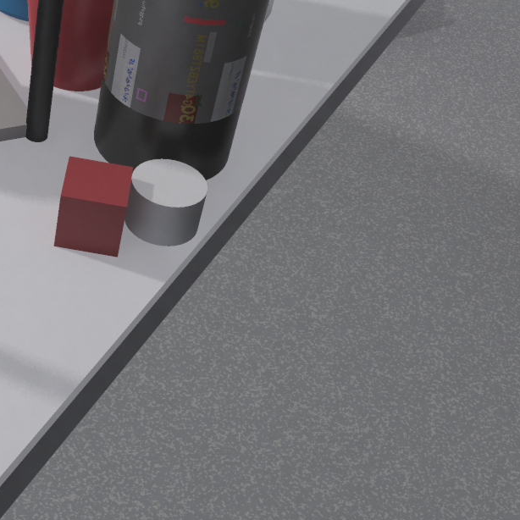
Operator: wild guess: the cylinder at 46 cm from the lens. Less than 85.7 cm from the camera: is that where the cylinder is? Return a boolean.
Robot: true
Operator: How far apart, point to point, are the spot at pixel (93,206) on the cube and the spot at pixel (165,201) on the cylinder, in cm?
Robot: The distance is about 3.8 cm.
